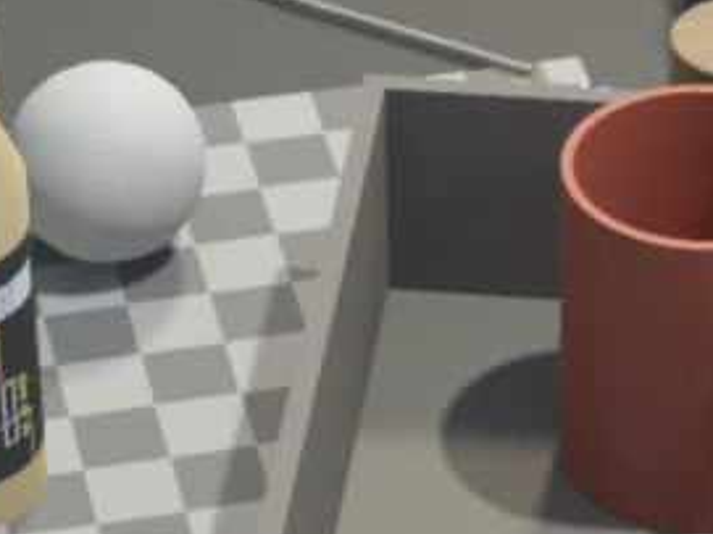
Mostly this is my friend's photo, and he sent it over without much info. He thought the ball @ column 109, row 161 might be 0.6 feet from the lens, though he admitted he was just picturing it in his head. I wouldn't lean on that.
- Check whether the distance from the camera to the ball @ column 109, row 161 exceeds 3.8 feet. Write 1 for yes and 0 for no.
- 1
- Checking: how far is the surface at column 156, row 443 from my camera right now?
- 4.5 feet.
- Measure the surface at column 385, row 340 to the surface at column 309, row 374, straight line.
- 0.4 feet.
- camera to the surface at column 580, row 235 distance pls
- 4.2 feet.
